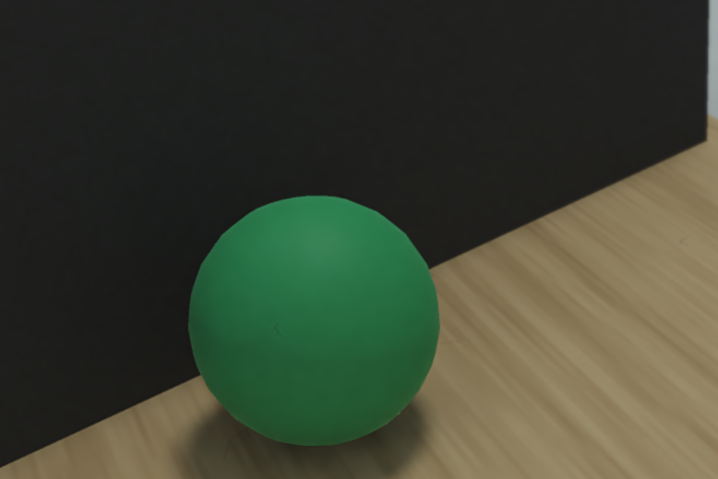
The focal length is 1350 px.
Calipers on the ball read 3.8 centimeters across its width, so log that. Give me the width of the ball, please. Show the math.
Actual size ≈ 3.8 cm (given)
No estimate is needed, so the answer is 3.8 cm.
